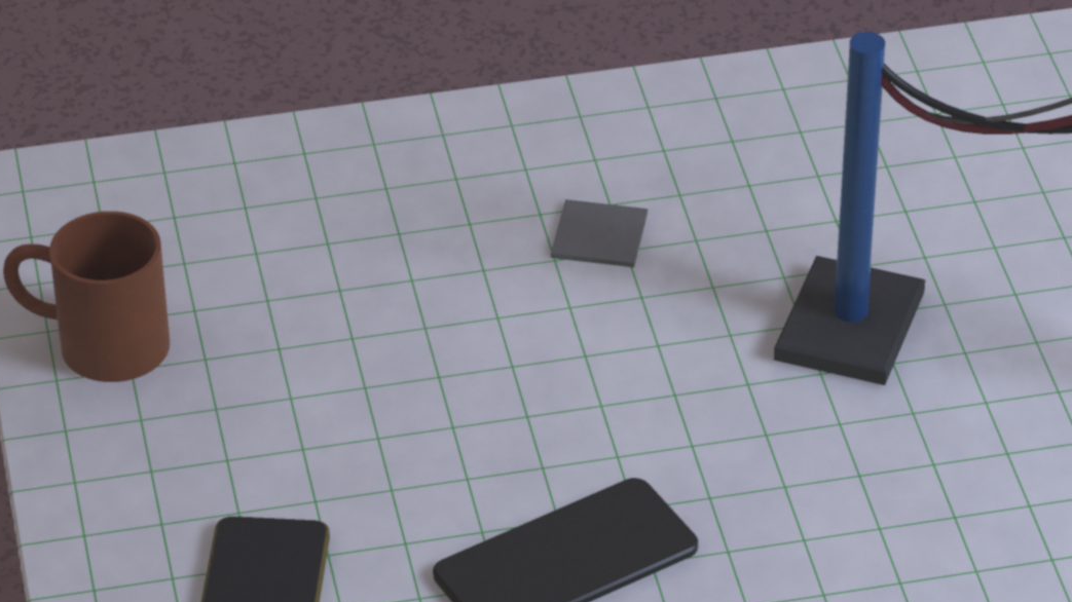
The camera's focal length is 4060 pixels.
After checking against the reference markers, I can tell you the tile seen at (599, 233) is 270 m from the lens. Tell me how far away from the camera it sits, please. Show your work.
270 m can't be right, so I'll go by the picture.
True span ≈ 5.5 cm
Endpoints: (558, 228), (640, 238)
Apparent span = √((640 − 558)² + (238 − 228)²) = 83 px
Distance from the camera = focal length × true span ÷ apparent span = 4060 × 5.5 ÷ 83 = 269.0 cm
